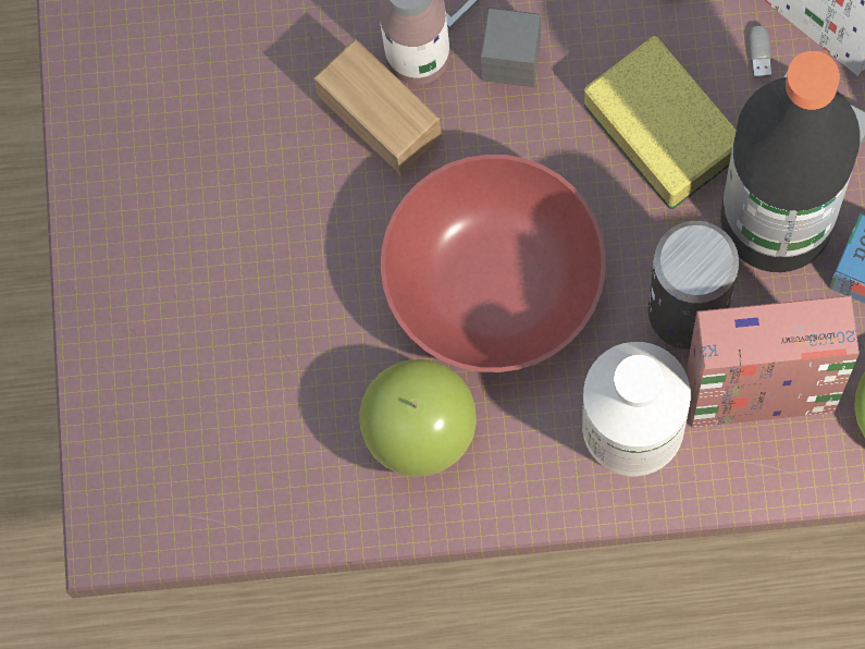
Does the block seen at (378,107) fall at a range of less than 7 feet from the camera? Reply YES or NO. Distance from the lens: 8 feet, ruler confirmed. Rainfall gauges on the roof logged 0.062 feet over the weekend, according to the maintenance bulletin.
NO

